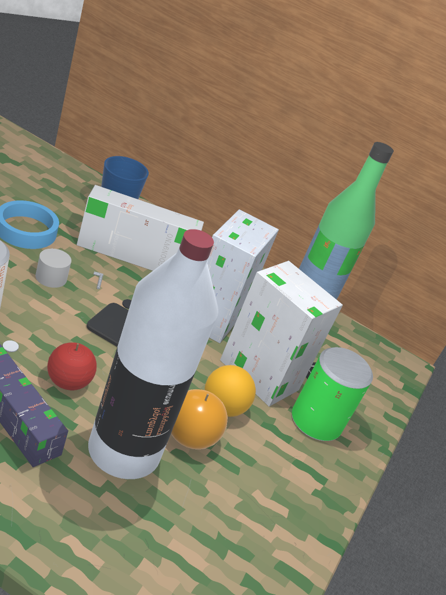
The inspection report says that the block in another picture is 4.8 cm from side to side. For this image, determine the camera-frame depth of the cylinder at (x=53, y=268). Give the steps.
Real span ≈ 4.4 cm
Edges: (38, 264), (68, 271)
Apparent span = √((68 − 38)² + (271 − 264)²) = 31 px
Focal length ≈ 770 px
Depth = focal length × real span ÷ apparent span = 770 × 4.4 ÷ 31 = 109.3 cm
